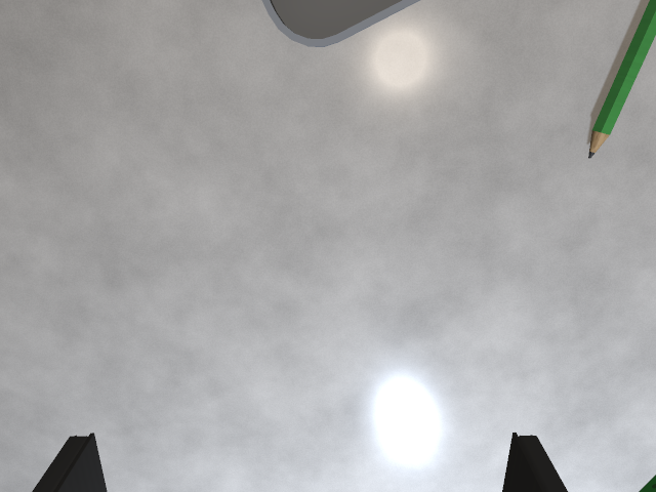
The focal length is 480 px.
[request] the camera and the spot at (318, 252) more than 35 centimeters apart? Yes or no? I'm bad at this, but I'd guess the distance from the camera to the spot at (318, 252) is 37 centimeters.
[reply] no
